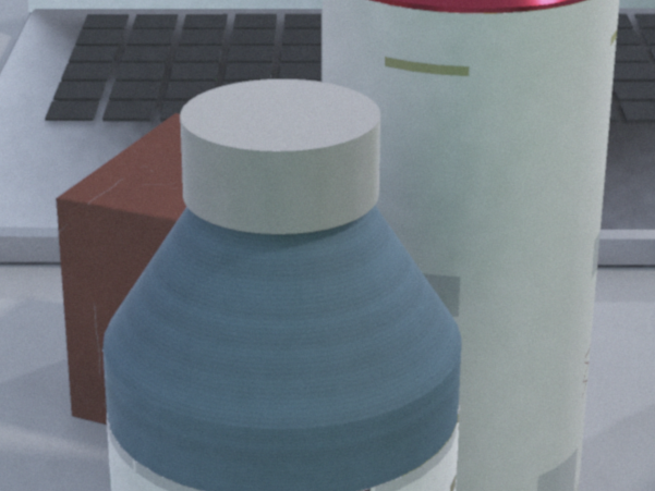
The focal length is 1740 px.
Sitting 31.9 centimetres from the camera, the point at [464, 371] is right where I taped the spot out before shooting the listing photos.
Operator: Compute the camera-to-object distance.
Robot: 31.9 centimetres.
